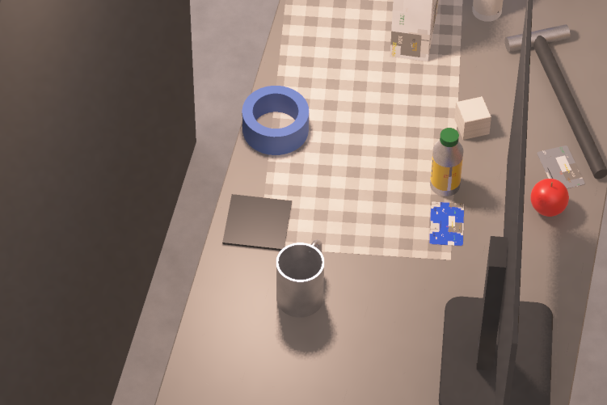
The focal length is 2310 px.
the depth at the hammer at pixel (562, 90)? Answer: The camera is 3.88 metres from the hammer at pixel (562, 90).
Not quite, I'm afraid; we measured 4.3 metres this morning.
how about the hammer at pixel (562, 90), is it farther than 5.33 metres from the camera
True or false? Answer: false
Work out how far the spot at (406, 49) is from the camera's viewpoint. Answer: The camera is 4.36 metres from the spot at (406, 49).
